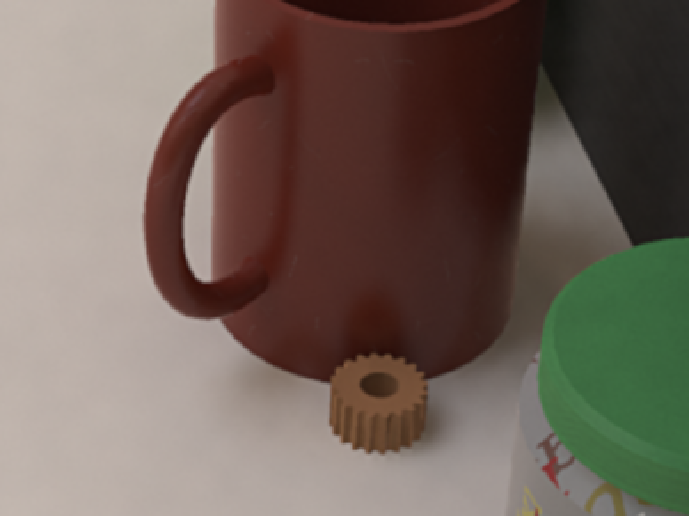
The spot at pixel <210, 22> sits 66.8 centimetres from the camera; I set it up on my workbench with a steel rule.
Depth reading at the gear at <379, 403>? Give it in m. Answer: 0.539 meters.
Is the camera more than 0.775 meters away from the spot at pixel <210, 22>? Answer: no
